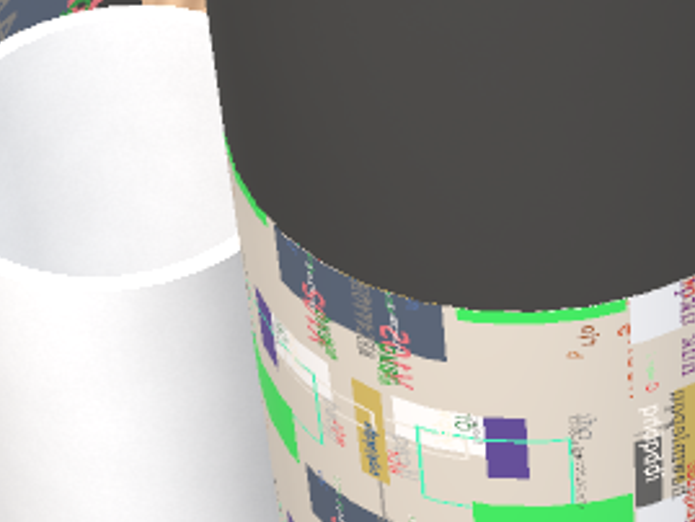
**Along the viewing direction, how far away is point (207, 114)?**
0.599 m.

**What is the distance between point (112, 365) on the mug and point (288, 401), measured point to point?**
0.047 m.

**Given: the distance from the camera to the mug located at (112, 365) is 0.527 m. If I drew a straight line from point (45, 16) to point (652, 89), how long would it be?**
0.25 m.

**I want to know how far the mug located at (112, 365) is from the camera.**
0.527 m.

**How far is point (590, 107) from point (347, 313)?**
0.054 m.

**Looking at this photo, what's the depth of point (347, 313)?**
0.461 m.

